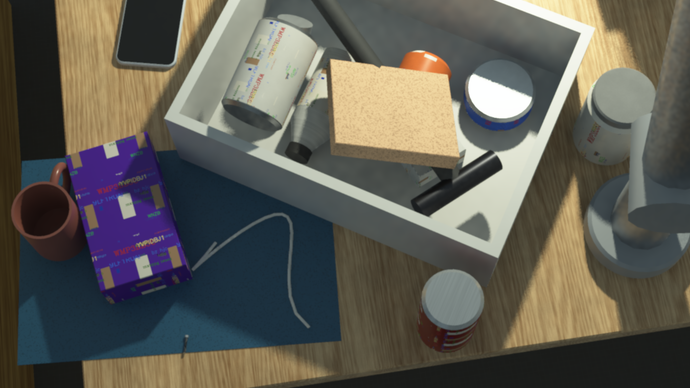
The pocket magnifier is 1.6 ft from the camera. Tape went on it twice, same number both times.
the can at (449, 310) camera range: 4 ft
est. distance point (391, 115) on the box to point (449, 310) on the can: 0.8 ft
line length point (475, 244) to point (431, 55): 0.9 ft
